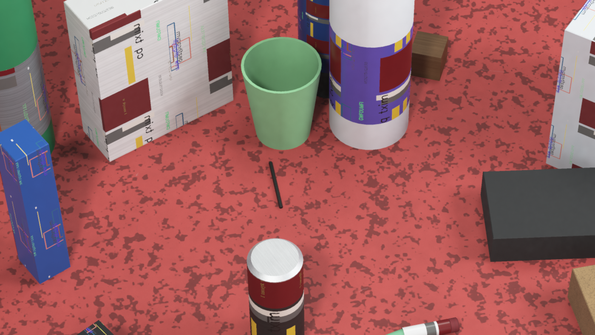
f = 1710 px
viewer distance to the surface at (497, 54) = 6.5 feet
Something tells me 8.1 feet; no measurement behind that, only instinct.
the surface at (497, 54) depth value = 6.5 feet
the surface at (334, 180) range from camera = 6.1 feet
